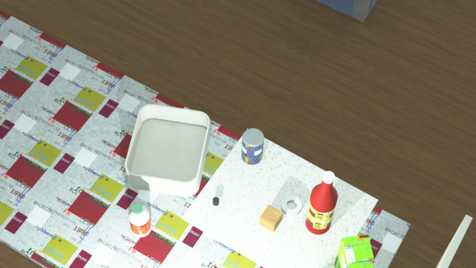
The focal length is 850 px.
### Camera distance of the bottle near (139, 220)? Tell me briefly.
The depth is 8ft.

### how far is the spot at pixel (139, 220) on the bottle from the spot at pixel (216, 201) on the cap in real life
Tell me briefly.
Roughly 0.8ft in a straight line.

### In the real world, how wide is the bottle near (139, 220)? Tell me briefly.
I'd put it at 0.2ft.

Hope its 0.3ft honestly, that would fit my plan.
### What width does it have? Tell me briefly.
Around 0.2ft across.

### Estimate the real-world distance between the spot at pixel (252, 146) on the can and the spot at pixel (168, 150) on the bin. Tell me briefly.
~0.9ft

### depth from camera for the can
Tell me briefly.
Maybe 8.3ft.

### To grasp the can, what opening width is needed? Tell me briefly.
About 0.2ft.

